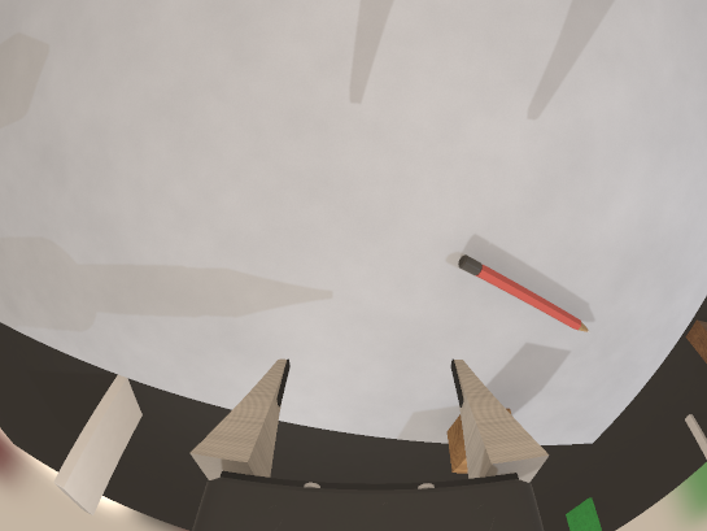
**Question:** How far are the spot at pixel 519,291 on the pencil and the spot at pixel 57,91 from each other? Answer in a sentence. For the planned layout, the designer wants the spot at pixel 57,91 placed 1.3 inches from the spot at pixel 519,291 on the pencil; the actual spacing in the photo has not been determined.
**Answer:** The spot at pixel 519,291 on the pencil and the spot at pixel 57,91 are 12.3 inches apart.

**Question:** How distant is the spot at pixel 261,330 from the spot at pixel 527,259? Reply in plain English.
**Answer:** Straight-line distance, the spot at pixel 527,259 to the spot at pixel 261,330: 6.8 inches.

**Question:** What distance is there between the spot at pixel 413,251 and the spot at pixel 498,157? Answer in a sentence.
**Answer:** Taking depth into account, the spot at pixel 413,251 and the spot at pixel 498,157 are 2.7 inches apart.

